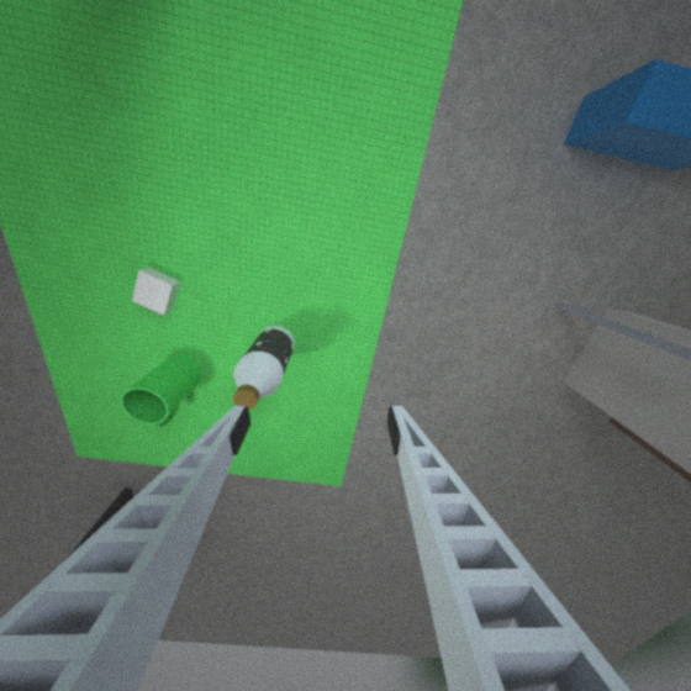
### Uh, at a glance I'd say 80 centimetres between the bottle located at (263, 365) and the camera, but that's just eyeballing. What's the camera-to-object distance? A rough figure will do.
Approximately 36 centimetres

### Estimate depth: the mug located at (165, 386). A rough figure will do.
Approximately 43 centimetres

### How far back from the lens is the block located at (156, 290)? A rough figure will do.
Approximately 43 centimetres

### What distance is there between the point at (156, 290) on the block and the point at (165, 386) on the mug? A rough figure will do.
Approximately 15 centimetres

